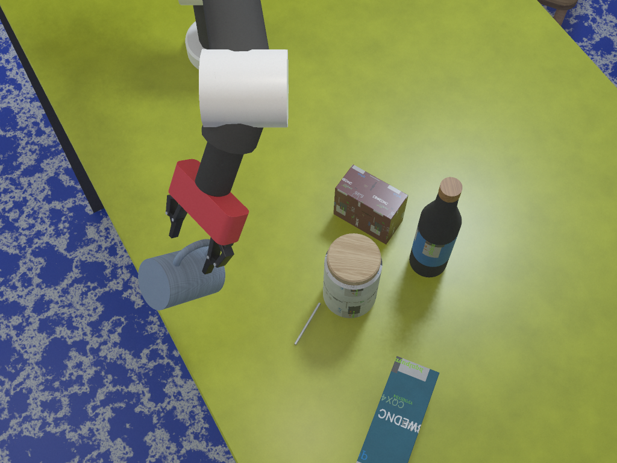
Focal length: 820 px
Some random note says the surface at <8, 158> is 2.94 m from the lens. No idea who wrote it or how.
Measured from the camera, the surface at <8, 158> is 2.48 m away.
